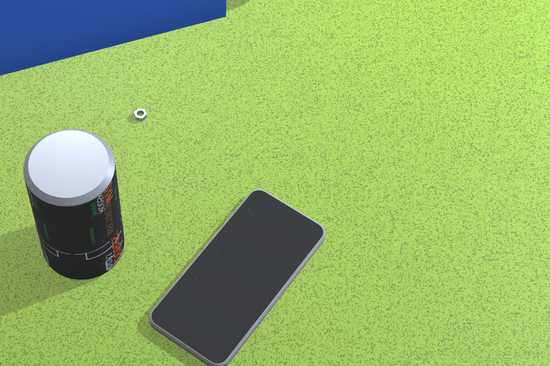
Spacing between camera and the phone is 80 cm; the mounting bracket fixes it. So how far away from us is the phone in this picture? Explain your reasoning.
Depth = 80.0 cm (from the question)
So the depth is 80.0 cm.
